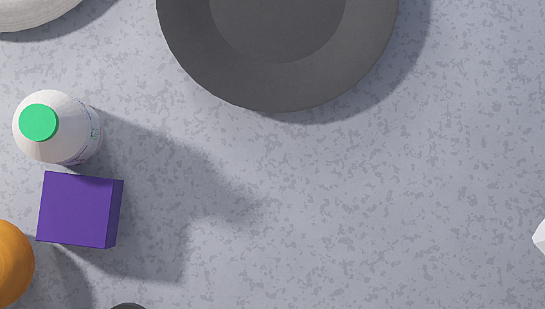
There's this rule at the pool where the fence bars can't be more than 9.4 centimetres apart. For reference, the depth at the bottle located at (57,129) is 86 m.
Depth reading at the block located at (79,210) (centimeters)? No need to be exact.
93 centimetres
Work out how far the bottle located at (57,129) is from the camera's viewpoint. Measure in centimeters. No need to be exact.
It looks closer to 86 centimetres, so I'd double-check that 86 m.
